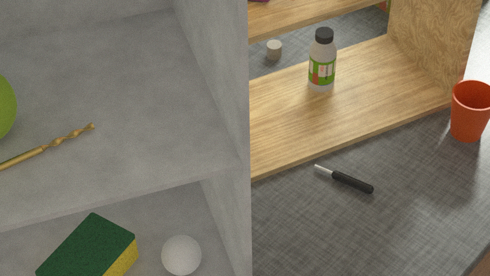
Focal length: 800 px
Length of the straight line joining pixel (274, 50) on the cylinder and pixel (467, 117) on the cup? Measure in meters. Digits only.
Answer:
0.36
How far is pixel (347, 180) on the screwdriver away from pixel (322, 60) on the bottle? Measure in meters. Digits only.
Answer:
0.21
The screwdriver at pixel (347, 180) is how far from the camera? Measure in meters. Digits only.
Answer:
1.22
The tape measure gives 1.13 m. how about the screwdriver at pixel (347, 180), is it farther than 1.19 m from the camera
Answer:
no
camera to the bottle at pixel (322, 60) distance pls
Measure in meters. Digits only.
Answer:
1.21
